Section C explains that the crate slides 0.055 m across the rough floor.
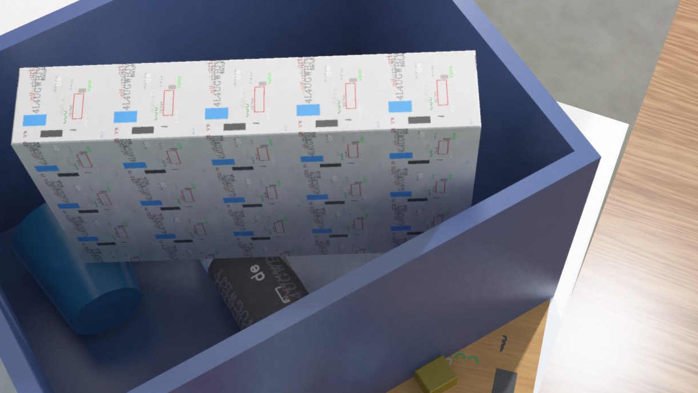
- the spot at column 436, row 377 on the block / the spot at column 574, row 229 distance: 0.161 m
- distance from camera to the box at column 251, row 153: 0.772 m
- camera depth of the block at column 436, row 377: 0.948 m
